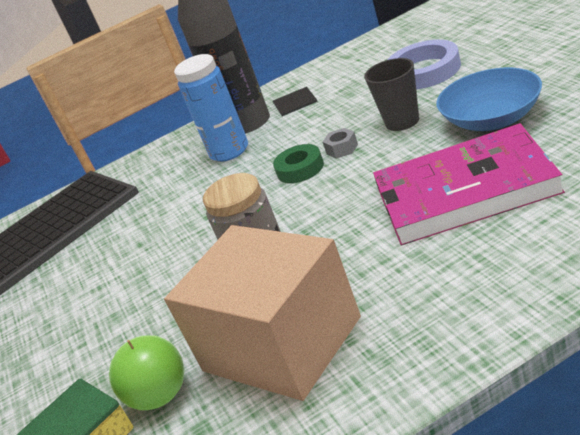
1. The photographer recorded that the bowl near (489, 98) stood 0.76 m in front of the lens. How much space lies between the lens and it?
0.76 m.
